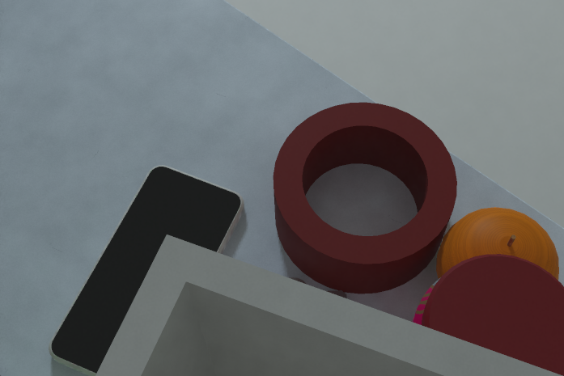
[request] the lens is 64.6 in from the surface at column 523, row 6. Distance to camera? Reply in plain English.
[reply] The range from the camera to the surface at column 523, row 6 is 64.6 in.
